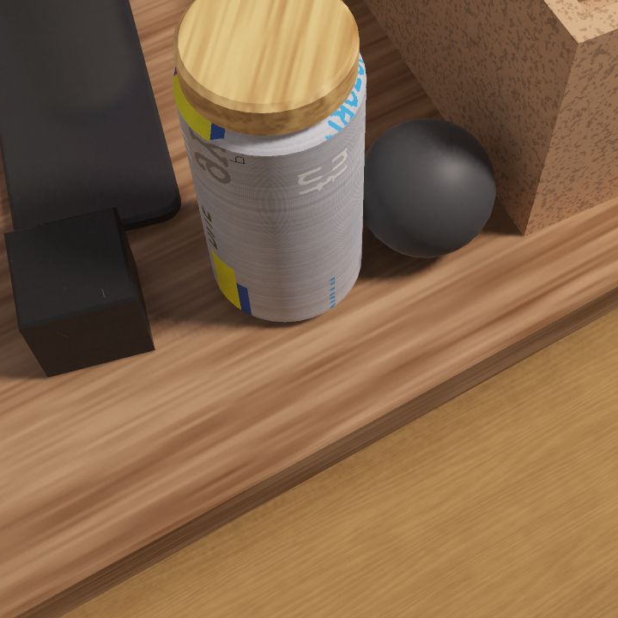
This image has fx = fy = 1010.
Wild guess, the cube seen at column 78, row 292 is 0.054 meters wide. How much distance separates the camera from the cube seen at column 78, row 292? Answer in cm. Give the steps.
Physical size ~ 4.7 cm
Edges: (15, 307), (138, 278)
Size in pixels = sqrt((138 - 15)**2 + (307 - 278)**2) = 126 px
Depth = focal length * physical size / size in pixels = 1010 * 4.7 / 126 = 37.7 cm
